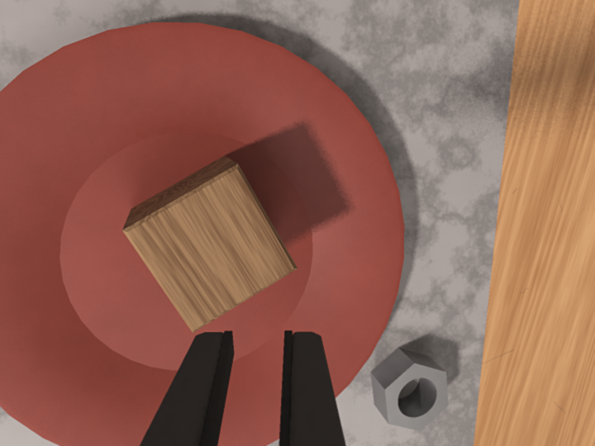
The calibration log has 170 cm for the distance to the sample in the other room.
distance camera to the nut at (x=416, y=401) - 29.2 cm.
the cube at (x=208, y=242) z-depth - 19.3 cm.
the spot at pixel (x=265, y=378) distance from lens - 26.2 cm.
